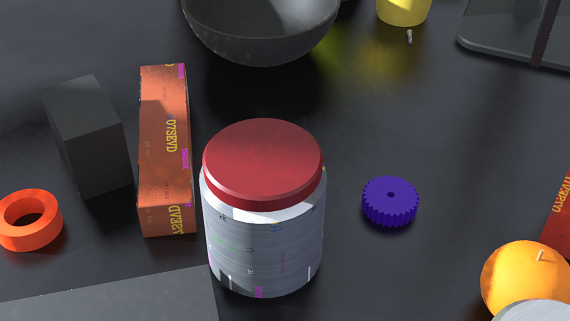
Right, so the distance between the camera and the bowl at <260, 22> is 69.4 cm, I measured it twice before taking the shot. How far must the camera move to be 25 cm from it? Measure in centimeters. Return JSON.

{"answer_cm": 44.4}

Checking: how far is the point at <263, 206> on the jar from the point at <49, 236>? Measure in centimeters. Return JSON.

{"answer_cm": 18.8}

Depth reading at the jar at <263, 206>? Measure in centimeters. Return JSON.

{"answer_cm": 38.2}

